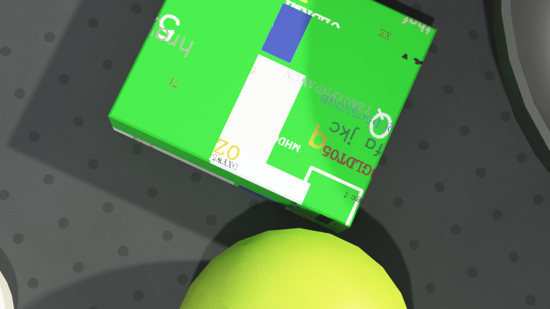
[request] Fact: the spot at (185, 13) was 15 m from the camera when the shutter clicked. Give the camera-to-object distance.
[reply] About 15 inches, going by the photo. Is 15 m a typo?
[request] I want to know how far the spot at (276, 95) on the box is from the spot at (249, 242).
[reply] Roughly 2 inches in a straight line.
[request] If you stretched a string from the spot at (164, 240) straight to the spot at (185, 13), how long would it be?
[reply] Just about 3 inches.
